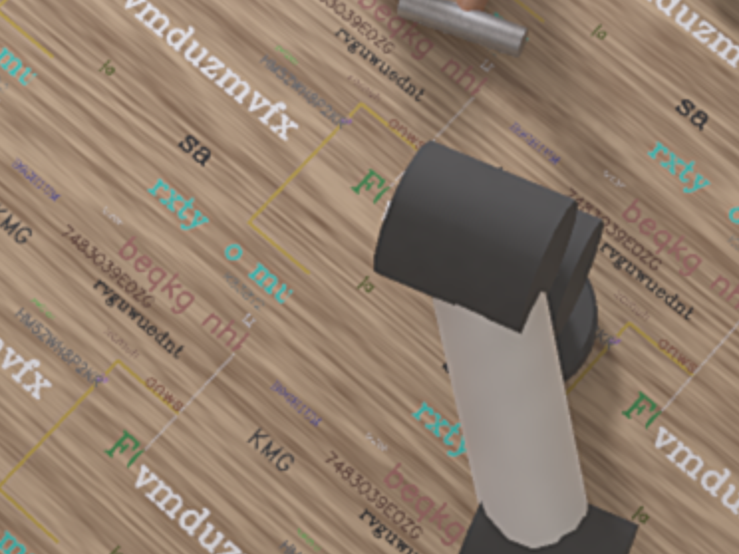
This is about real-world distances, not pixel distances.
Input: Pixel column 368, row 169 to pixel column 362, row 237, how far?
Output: 0.06 m.
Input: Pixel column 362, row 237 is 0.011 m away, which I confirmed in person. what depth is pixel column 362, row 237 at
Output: 0.011 m can't be right. It looks like about 1.77 m.
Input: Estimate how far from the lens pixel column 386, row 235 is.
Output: 1.36 m.
